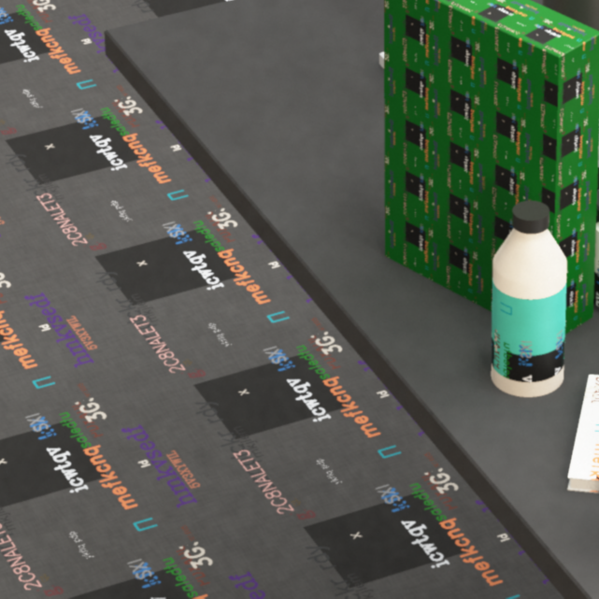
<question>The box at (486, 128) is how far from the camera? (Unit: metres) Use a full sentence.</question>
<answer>Measured from the camera, the box at (486, 128) is 3.07 m away.</answer>
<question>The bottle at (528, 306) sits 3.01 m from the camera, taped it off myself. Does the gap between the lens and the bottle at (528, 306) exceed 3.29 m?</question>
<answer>nope</answer>
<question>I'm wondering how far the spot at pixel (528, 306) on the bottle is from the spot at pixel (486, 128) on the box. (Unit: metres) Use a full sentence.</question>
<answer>Between the spot at pixel (486, 128) on the box and the spot at pixel (528, 306) on the bottle, the distance is 0.16 m.</answer>
